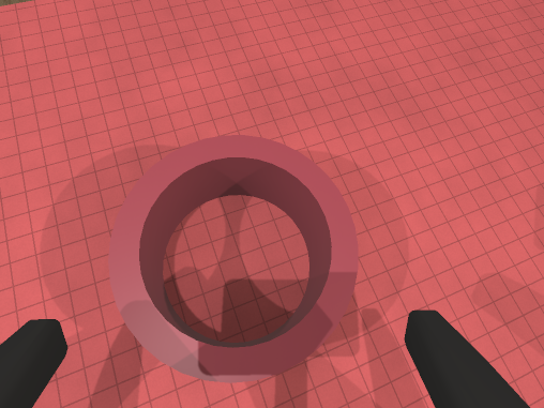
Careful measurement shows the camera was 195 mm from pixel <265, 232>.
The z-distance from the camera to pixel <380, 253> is 197 mm.
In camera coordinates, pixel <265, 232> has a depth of 195 mm.
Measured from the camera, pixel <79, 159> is 199 mm away.
